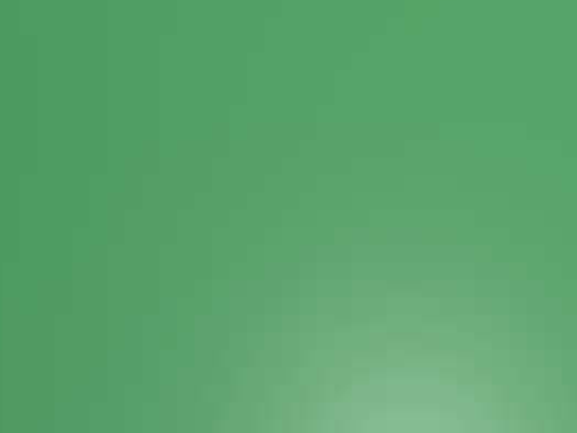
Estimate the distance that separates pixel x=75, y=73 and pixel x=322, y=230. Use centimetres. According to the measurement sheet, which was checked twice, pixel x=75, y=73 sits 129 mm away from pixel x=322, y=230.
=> Using the given value, 12.9 centimeters.
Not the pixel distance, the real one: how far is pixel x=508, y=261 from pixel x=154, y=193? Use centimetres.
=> Straight line: 16.6 centimeters.
